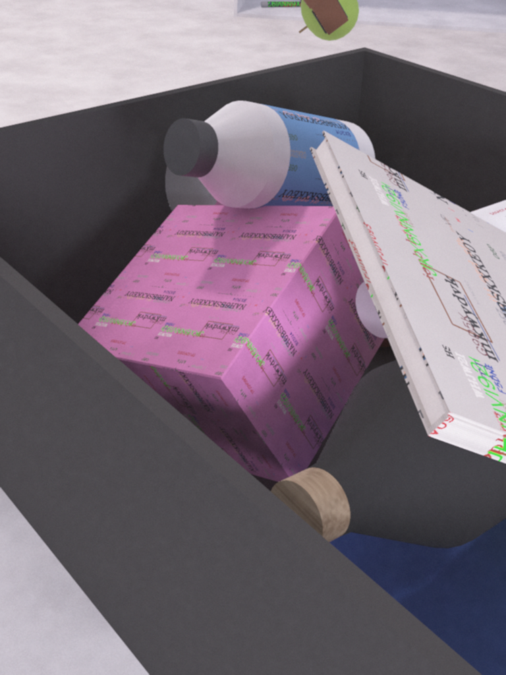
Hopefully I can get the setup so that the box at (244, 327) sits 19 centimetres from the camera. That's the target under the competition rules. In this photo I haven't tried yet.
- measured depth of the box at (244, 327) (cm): 40.9
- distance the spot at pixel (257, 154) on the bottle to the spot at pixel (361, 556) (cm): 22.1
